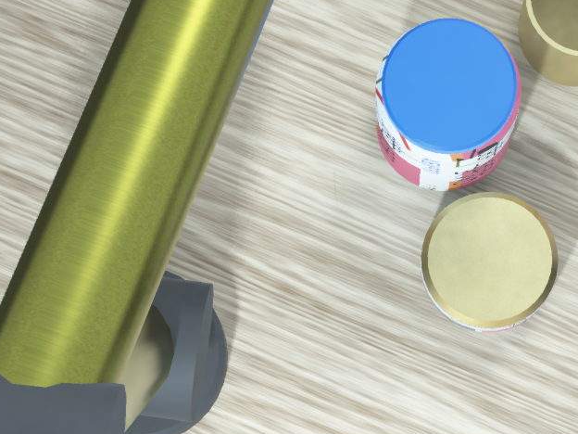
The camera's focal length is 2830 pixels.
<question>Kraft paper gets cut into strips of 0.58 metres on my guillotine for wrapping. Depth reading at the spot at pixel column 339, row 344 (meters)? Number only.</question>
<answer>1.78</answer>
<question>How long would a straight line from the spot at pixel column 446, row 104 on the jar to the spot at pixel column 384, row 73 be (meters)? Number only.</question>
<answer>0.04</answer>
